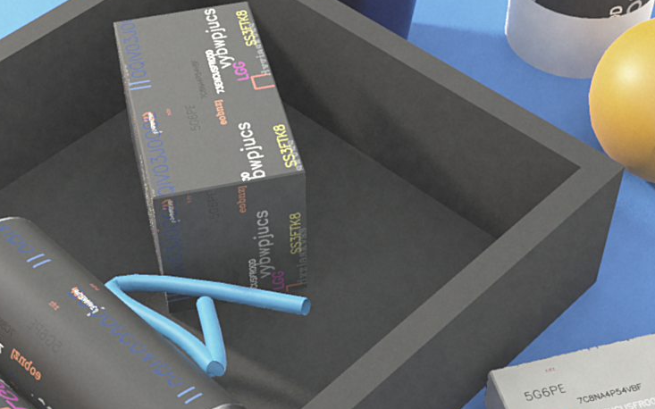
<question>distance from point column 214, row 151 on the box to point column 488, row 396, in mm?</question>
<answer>My estimate is 155 mm.</answer>
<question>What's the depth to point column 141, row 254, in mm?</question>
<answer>Estimated at 595 mm.</answer>
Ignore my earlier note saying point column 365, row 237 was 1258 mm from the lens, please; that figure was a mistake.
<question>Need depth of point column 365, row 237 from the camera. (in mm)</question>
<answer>603 mm or so.</answer>
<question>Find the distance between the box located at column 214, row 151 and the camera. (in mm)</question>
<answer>The depth is 533 mm.</answer>
